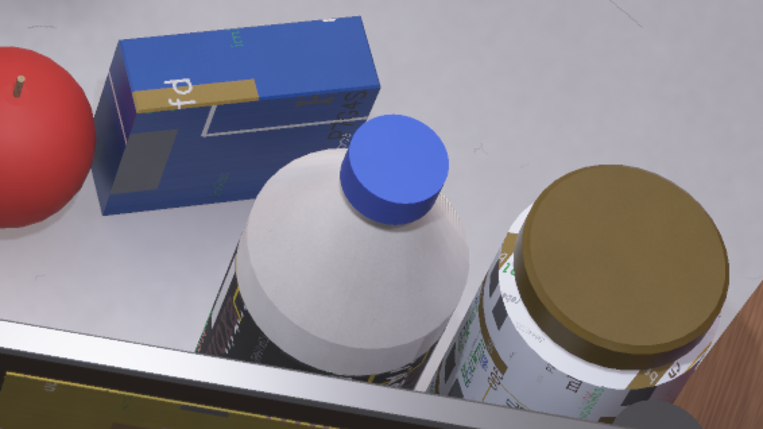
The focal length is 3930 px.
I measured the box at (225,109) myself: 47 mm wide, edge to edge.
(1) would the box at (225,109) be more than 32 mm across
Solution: Yes
